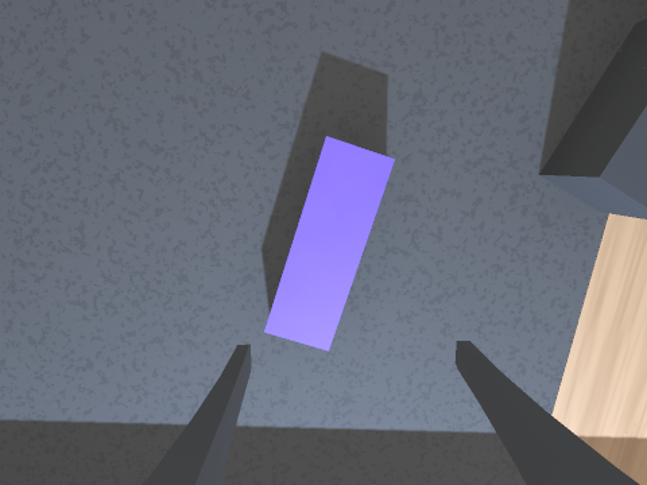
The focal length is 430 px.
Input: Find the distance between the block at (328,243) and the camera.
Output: about 220mm
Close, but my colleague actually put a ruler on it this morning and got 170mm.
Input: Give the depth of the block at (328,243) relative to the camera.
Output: 170mm
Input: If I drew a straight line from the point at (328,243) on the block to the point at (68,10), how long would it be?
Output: about 138mm
